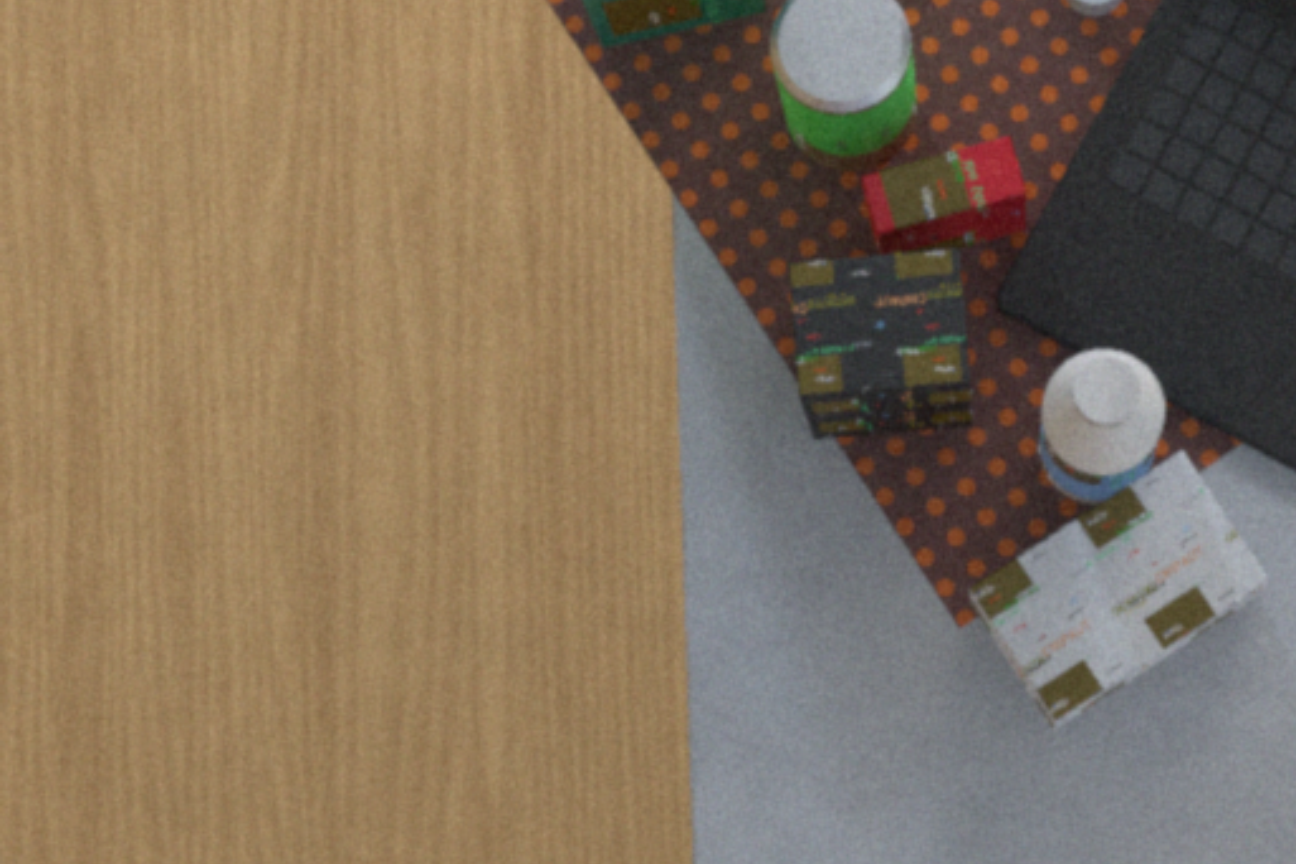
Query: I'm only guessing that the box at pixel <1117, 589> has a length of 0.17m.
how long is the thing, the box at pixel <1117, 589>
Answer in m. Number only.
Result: 0.12
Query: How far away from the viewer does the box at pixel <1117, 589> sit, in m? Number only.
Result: 1.5
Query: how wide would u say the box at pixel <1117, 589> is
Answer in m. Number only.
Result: 0.08
